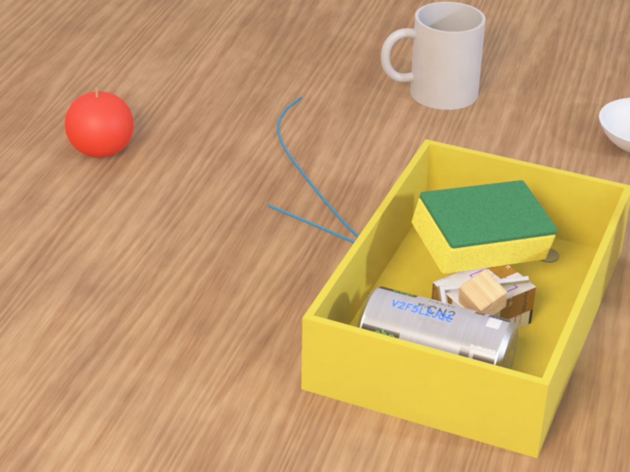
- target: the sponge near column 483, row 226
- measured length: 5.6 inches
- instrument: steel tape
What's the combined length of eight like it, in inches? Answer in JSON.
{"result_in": 44.8}
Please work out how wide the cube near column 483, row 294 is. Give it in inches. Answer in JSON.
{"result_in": 1.7}
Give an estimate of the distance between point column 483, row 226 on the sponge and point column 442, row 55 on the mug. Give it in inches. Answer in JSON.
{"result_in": 17}
